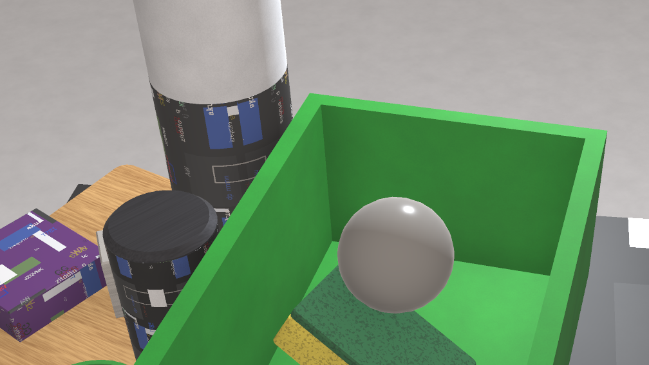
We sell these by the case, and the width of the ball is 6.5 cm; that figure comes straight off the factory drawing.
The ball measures 6.5 cm across.
